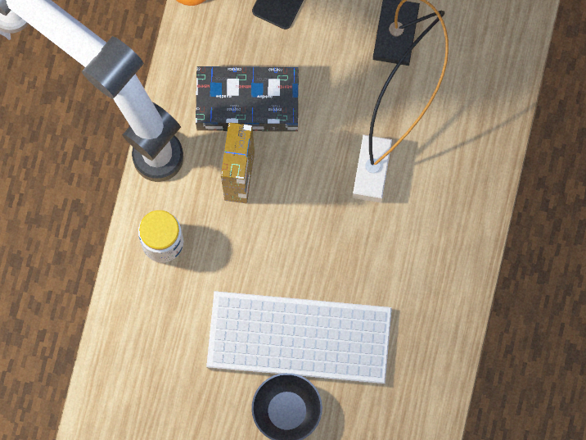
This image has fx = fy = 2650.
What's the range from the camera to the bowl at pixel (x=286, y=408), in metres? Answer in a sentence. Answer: Seen from the camera, the bowl at pixel (x=286, y=408) lies at a depth of 4.4 meters.
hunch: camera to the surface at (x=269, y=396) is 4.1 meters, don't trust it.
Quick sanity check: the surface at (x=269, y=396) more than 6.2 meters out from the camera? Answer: no
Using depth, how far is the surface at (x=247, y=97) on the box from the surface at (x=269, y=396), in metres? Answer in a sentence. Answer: As the crow flies, the surface at (x=247, y=97) on the box to the surface at (x=269, y=396) is 0.5 meters.
